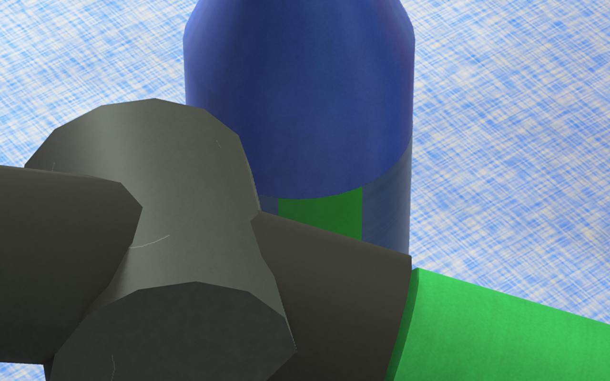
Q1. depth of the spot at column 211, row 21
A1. 87.1 cm

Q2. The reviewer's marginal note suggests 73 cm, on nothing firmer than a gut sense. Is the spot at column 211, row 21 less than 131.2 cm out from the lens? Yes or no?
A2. yes

